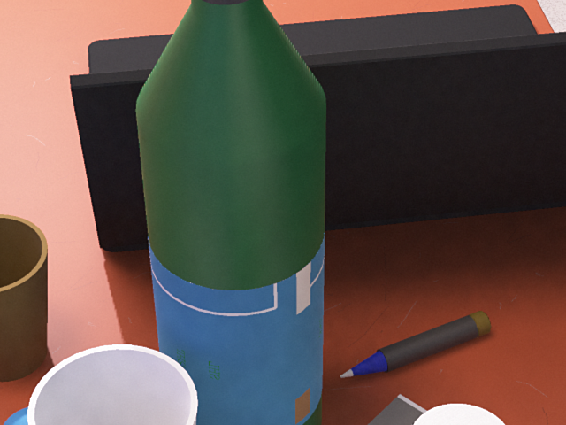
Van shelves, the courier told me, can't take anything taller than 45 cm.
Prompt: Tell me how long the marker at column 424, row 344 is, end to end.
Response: 10 cm

